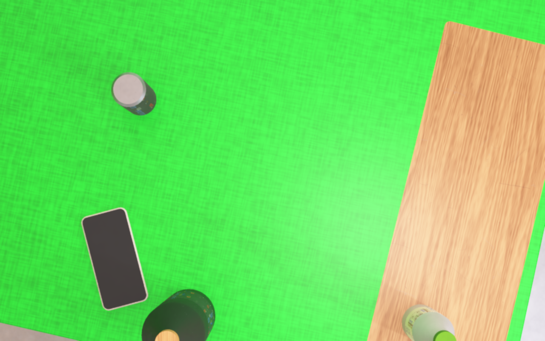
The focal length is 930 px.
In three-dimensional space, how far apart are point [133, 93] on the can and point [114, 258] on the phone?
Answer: Close to 0.29 m.
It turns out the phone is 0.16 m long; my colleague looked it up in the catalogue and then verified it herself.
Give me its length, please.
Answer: According to the information above, 0.16 m.
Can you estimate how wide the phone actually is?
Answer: 0.08 m
